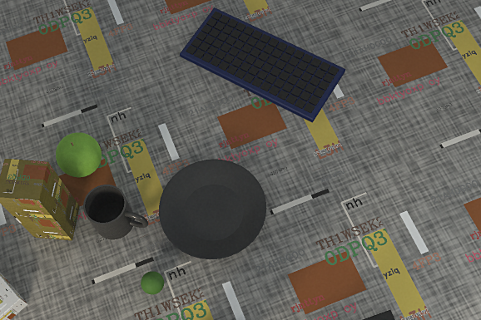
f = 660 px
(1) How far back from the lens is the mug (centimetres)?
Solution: Looks like 120.3 cm.
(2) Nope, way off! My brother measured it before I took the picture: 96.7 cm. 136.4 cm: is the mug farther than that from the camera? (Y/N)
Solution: N
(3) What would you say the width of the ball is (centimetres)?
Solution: 3 cm wide.
